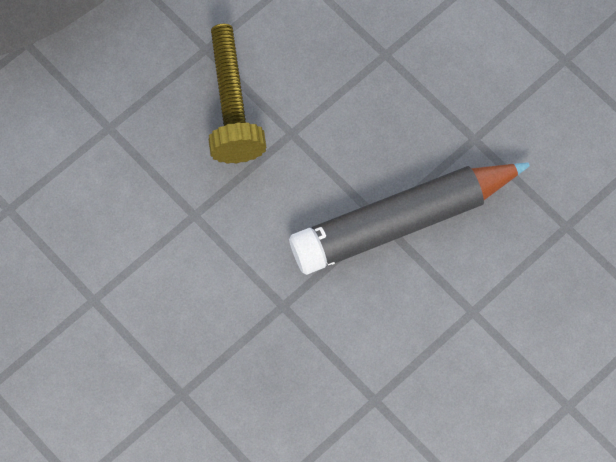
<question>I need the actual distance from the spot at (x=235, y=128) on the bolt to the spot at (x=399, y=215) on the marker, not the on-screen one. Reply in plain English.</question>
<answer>Estimated: 6.2 cm.</answer>
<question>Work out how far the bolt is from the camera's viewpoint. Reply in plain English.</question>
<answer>Maybe 62.6 cm.</answer>
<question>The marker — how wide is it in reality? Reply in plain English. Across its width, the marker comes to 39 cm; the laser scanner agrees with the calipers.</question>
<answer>About 1.4 cm, going by the photo. Is 39 cm a typo?</answer>
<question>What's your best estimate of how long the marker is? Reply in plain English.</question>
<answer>About 8.7 cm.</answer>
